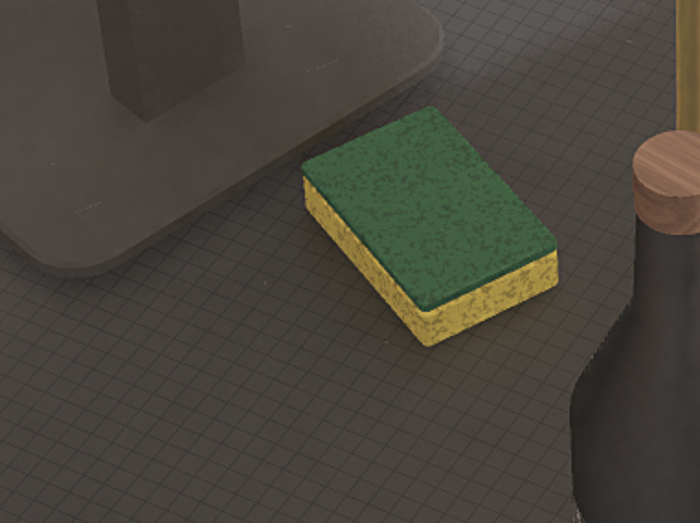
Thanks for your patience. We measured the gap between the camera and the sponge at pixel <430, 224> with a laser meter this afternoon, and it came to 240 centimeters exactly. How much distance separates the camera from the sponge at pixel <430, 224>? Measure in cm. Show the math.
Distance from the camera: about 240.0 cm (as stated)
There's nothing to calculate: the depth is 240.0 cm.
